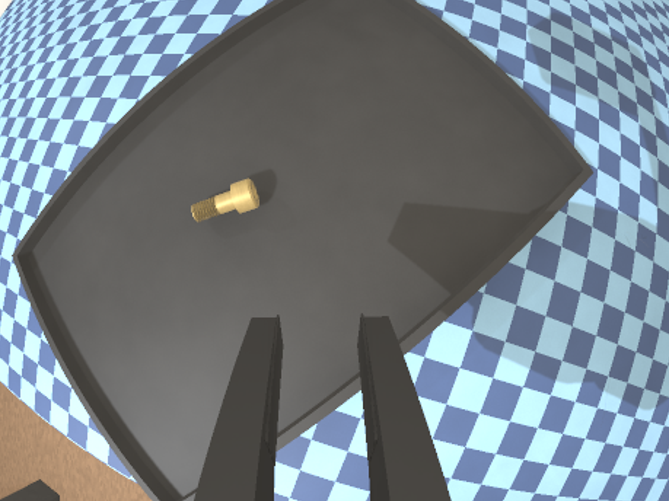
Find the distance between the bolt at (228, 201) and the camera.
162 mm
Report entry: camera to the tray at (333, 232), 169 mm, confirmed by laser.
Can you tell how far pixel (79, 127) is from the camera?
197 mm
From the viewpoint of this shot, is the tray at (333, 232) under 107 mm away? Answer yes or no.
No
